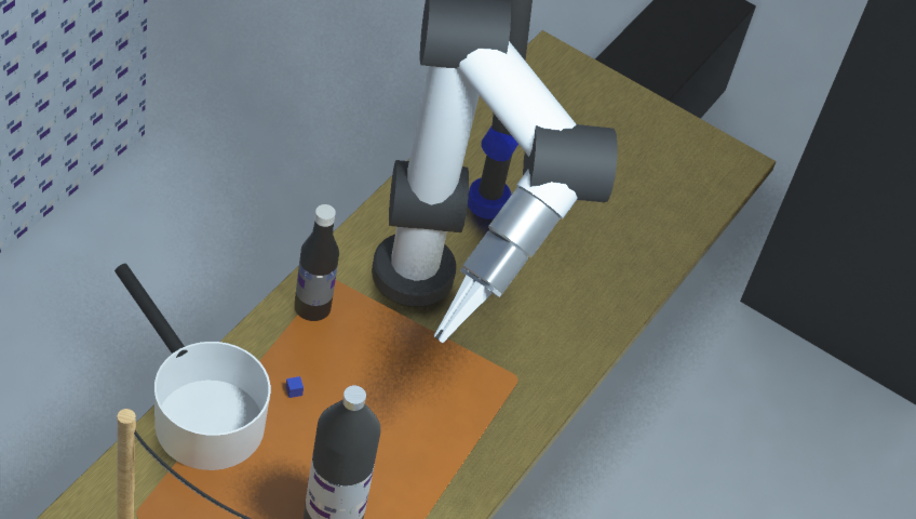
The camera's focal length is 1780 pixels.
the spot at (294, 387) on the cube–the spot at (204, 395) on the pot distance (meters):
0.14
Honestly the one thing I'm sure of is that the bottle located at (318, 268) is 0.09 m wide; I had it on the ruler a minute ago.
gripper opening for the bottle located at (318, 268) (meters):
0.09
